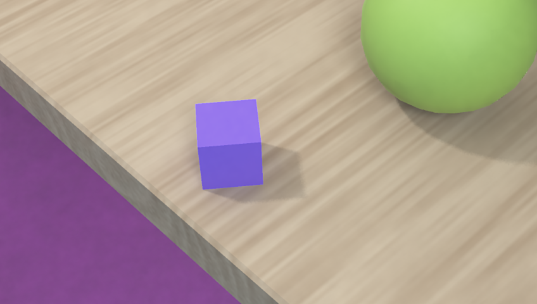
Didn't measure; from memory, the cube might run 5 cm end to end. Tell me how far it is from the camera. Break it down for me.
True size ≈ 3.8 cm
Opposite edges: (225, 101), (232, 187)
Apparent size = √((232 - 225)² + (187 - 101)²) = 86 px
Focal length ≈ 870 px
Distance = focal length · true size / apparent size = 870 · 3.8 / 86 = 38.4 cm
